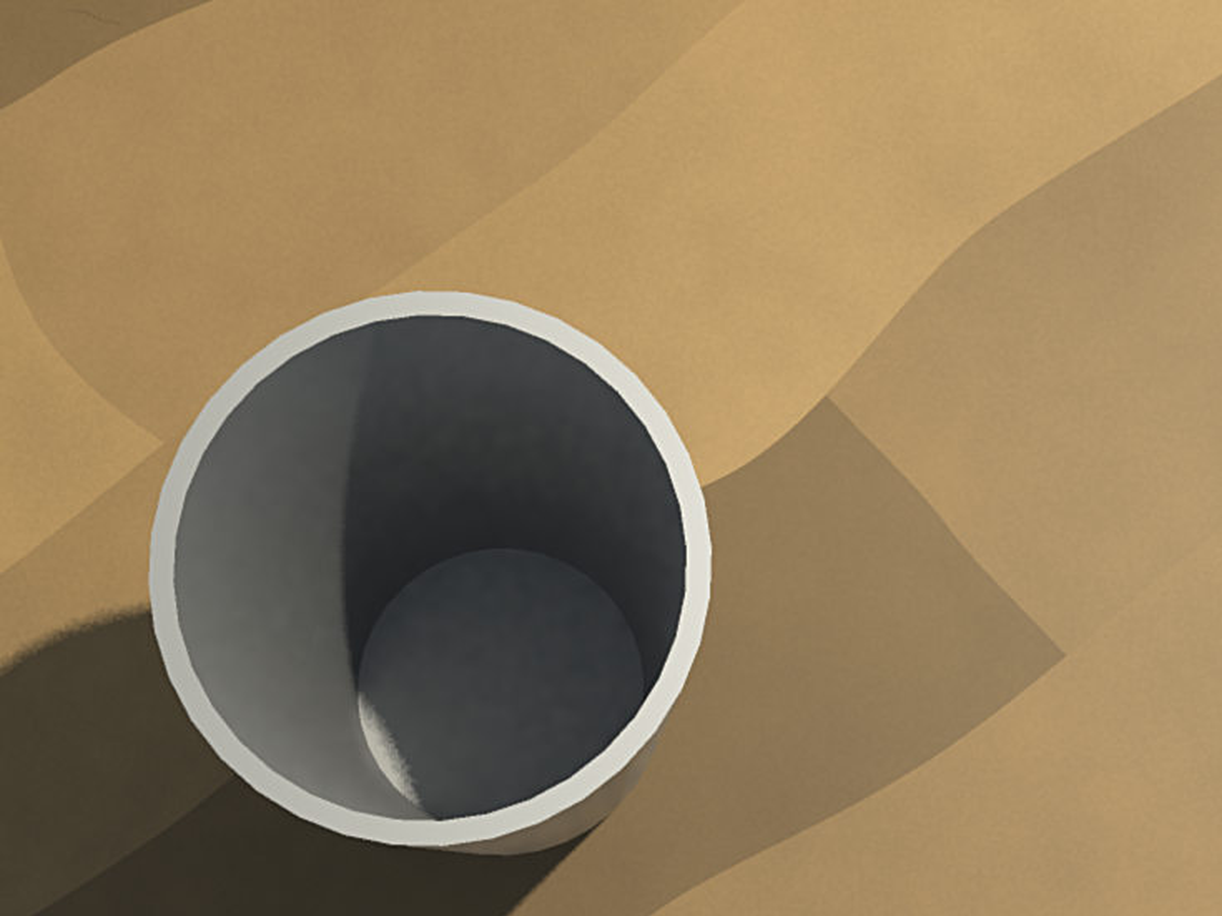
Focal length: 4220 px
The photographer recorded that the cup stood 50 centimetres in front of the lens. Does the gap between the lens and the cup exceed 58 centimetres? No.
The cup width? 5 centimetres.
